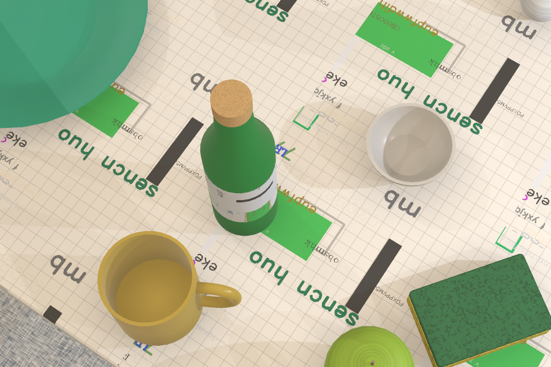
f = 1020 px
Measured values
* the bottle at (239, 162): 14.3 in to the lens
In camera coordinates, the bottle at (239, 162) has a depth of 14.3 in.
